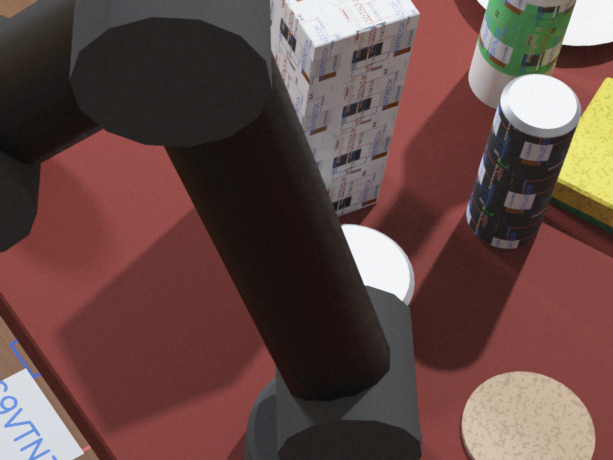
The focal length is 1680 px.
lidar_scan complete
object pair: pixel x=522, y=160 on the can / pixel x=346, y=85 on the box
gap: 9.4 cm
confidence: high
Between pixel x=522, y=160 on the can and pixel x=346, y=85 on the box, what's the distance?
9.4 cm

